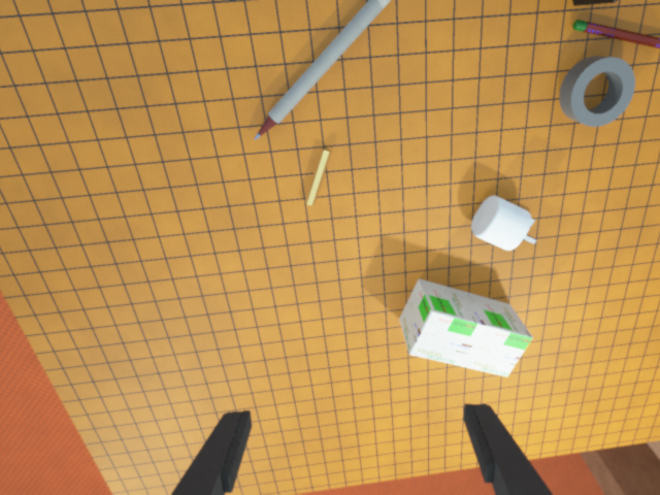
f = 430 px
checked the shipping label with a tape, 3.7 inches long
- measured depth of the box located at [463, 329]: 14.8 inches
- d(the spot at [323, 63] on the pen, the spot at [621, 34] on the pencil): 9.1 inches
